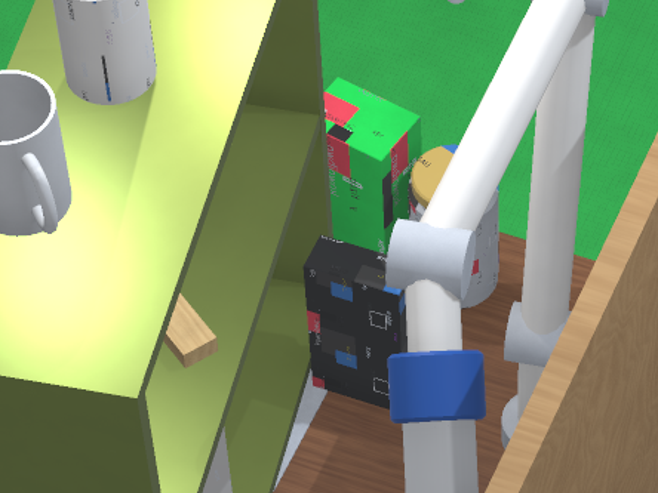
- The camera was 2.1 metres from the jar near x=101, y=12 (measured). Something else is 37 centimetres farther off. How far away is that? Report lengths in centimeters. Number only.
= 247
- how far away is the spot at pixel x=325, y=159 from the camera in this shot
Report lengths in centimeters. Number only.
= 255
